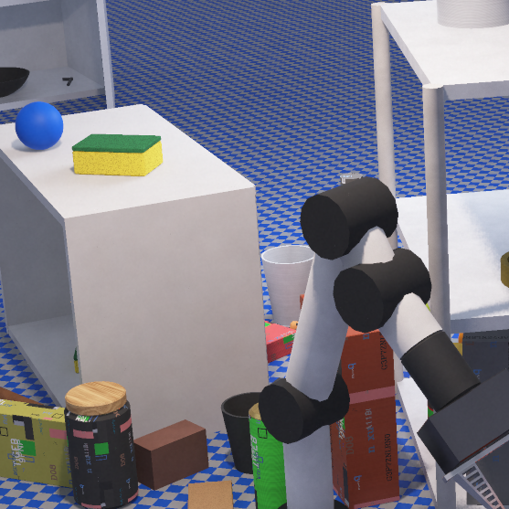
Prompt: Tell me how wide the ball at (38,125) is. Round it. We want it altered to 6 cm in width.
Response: around 7 cm

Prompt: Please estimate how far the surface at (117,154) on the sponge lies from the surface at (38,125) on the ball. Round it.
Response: around 17 cm

